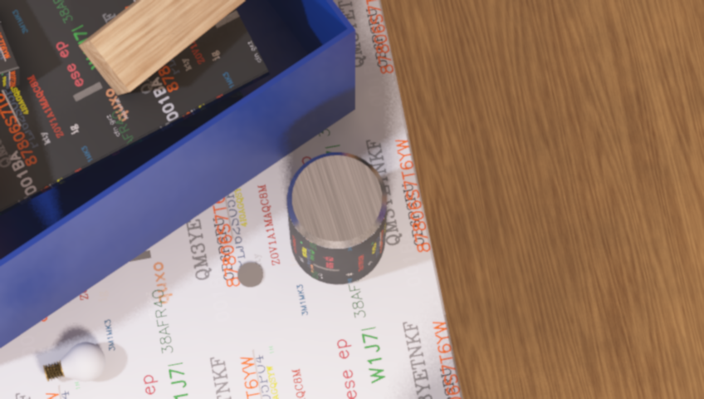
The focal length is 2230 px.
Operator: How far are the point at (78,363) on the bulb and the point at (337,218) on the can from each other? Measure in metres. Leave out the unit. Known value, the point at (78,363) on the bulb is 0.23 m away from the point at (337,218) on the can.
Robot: 0.23
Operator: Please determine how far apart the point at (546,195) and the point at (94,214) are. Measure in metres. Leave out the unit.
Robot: 1.05
